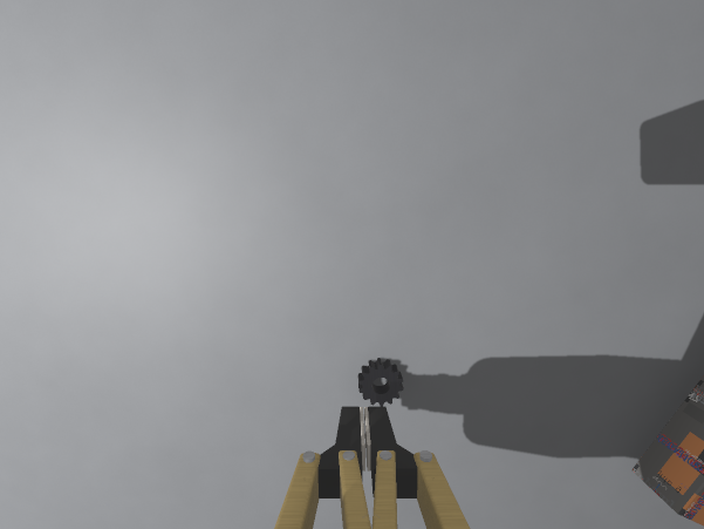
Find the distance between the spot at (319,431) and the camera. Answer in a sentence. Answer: The distance from the camera to the spot at (319,431) is 214mm.
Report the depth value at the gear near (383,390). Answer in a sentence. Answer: The distance from the camera to the gear near (383,390) is 205mm.
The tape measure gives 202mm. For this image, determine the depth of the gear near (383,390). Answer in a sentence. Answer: The range from the camera to the gear near (383,390) is 202mm.
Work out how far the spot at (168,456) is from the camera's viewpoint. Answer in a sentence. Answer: The range from the camera to the spot at (168,456) is 211mm.
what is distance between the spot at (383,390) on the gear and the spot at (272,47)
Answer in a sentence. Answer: The vector from the spot at (383,390) on the gear to the spot at (272,47) has a length of 183mm.
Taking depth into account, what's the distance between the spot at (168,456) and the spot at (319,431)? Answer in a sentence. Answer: The vector from the spot at (168,456) to the spot at (319,431) has a length of 91mm.
